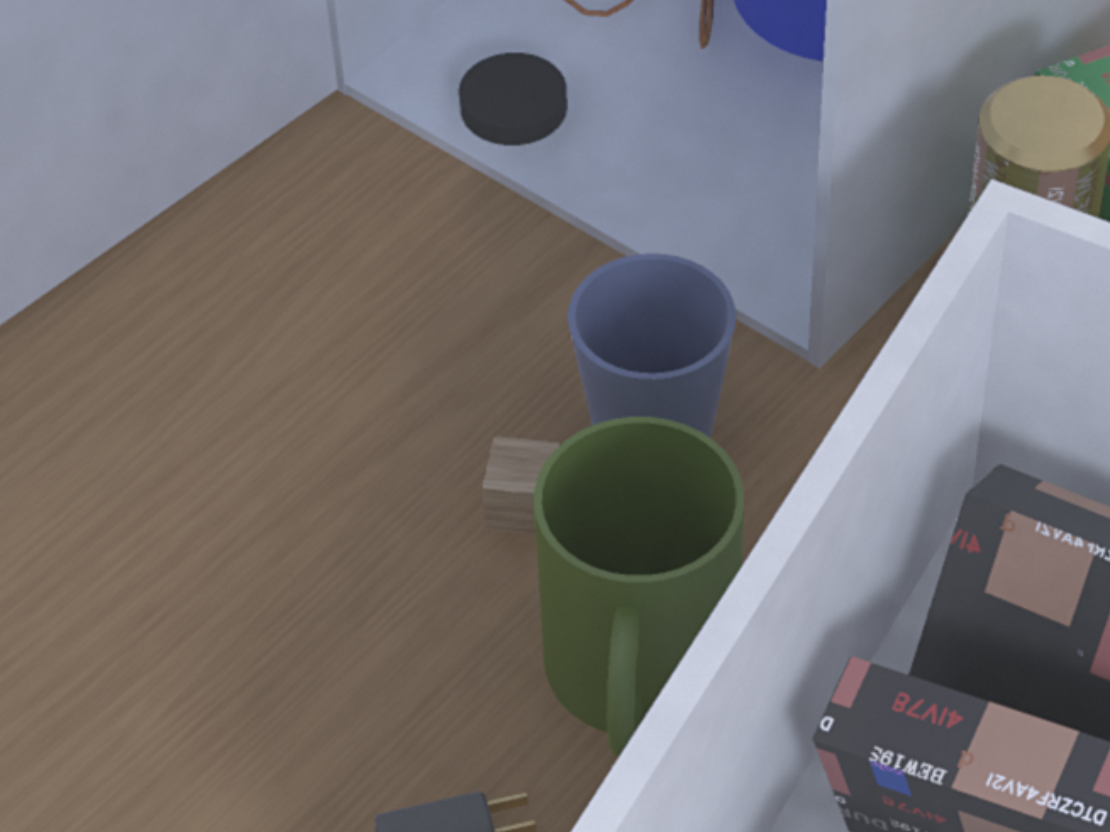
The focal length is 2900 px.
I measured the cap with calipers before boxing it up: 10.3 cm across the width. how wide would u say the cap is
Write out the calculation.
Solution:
Physical size ~ 10.3 cm (your figure)
No estimate is needed, so the answer is 10.3 cm.
